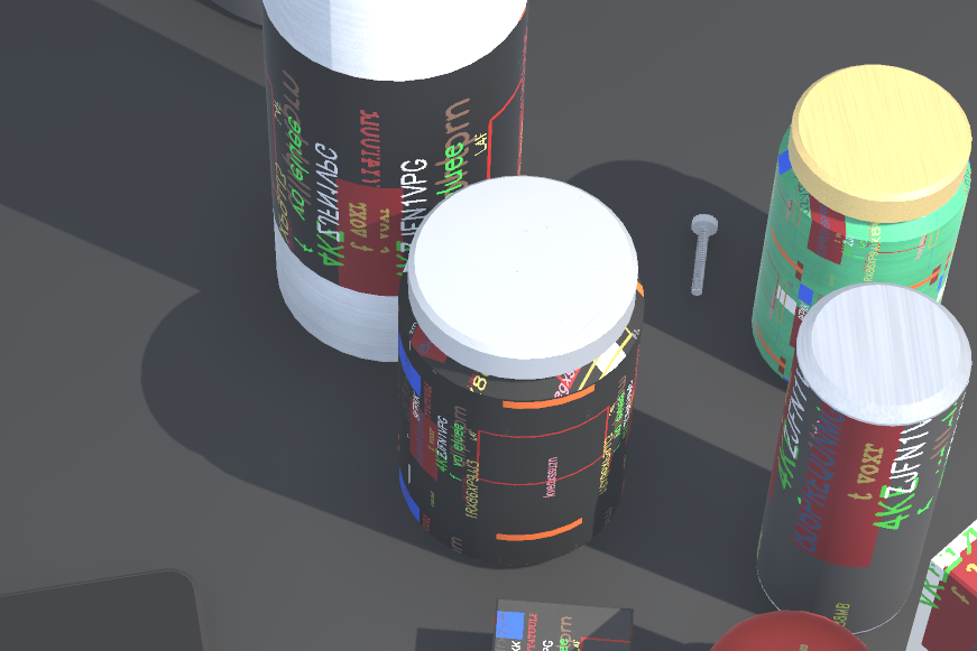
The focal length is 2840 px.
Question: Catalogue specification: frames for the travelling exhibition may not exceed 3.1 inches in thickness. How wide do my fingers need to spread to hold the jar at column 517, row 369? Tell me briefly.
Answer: Maybe 3 inches.

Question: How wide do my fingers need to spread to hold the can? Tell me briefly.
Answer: Maybe 2 inches.

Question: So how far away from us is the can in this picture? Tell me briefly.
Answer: 34 inches.

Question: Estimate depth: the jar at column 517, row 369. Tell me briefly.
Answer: 34.6 inches, roughly.

